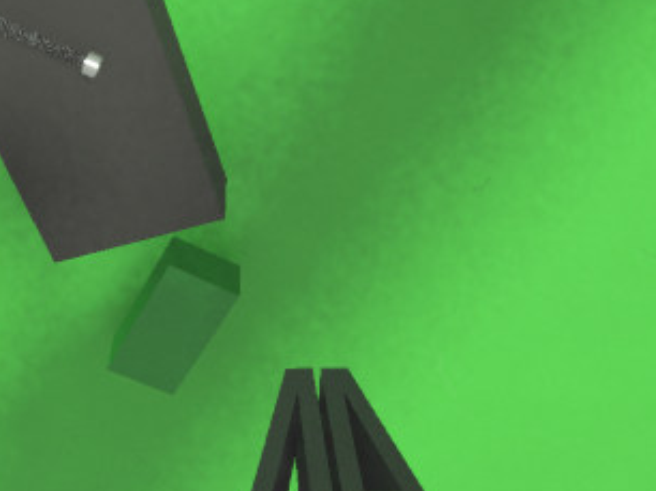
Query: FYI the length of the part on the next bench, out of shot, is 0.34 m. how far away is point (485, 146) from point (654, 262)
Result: 0.08 m.
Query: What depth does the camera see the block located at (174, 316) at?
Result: 0.278 m.
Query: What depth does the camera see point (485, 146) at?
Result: 0.274 m.
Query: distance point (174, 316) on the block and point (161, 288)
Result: 0.012 m.
